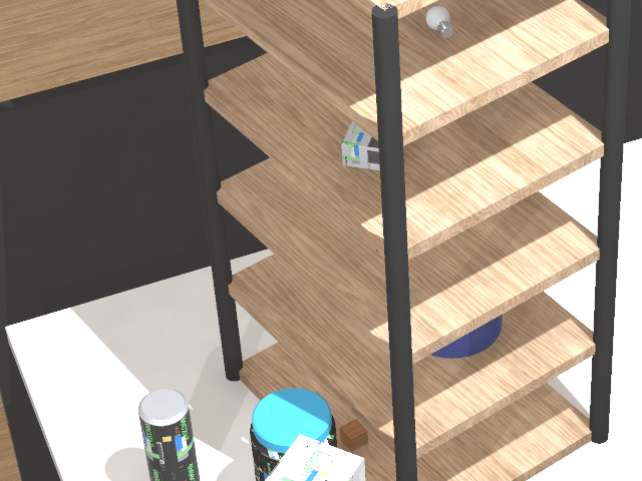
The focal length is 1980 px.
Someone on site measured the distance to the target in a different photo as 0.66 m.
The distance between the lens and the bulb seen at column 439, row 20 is 1.81 m.
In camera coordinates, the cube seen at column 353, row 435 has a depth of 2.15 m.
